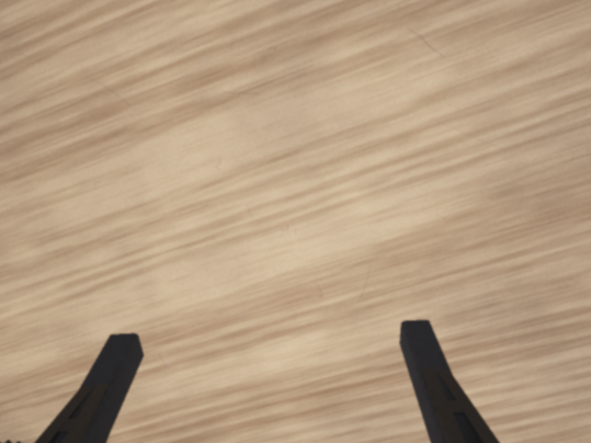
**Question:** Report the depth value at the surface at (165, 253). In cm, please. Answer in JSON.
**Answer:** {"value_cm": 19.2}

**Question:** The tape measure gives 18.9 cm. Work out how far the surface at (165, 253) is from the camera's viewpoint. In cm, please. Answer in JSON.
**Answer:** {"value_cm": 18.9}

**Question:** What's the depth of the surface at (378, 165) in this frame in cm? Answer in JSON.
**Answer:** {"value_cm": 17.1}

